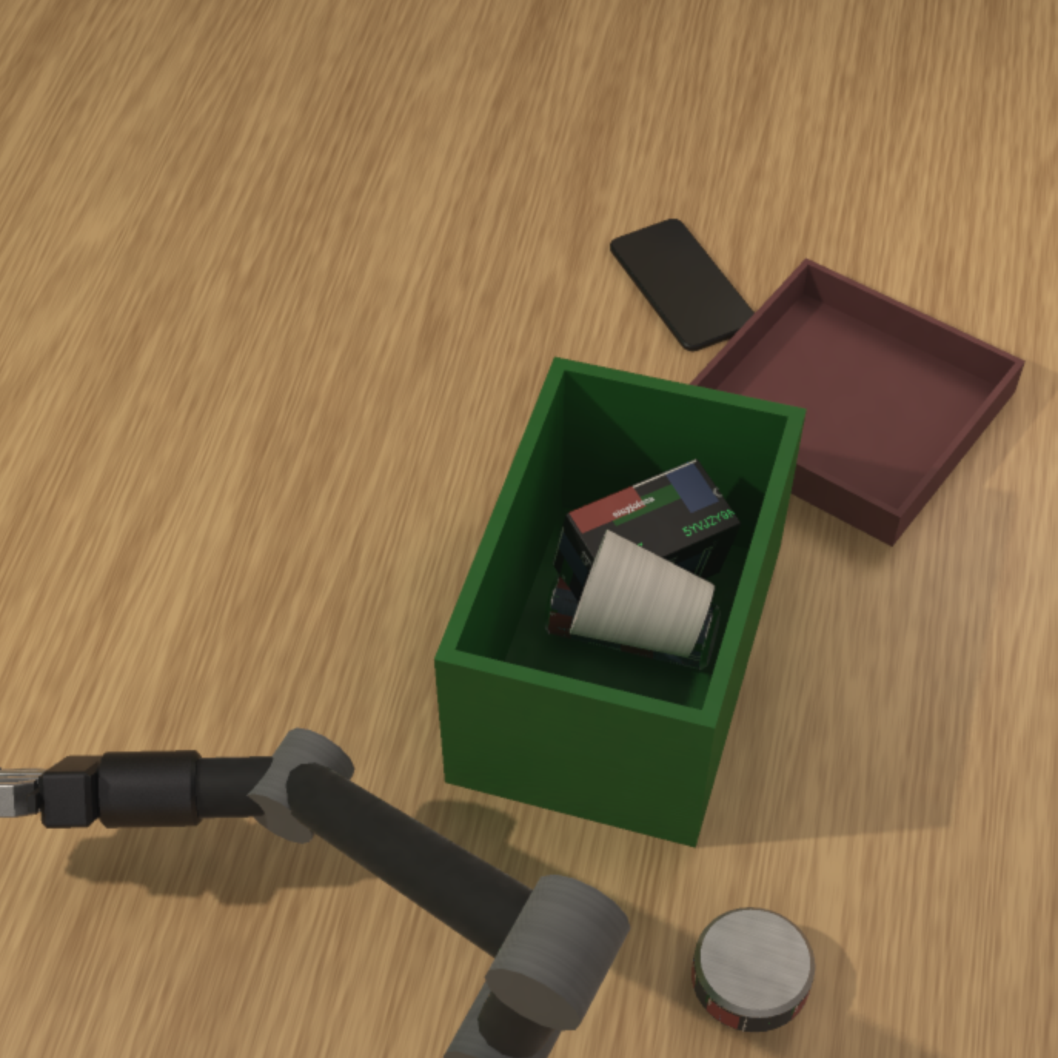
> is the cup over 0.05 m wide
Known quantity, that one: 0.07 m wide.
Yes
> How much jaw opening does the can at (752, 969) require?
0.07 m
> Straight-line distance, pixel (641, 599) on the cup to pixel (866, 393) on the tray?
0.35 m
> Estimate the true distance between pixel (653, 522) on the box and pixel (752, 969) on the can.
0.27 m
